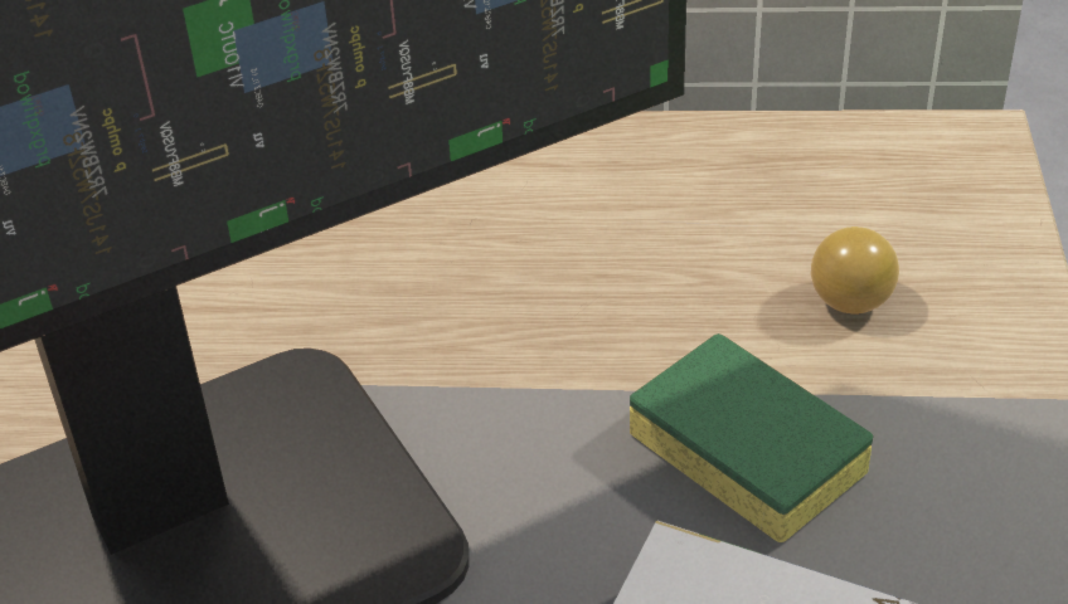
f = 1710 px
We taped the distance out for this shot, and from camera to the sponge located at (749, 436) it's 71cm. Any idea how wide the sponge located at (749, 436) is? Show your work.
Depth: about 71.0 cm (as stated)
Opposite edges: (707, 490), (789, 378)
Span in the image = sqrt((789 - 707)^2 + (490 - 378)^2) = 139 px
Actual span = depth * span in the image / focal length = 71.0 * 139 / 1710 = 5.8 cm
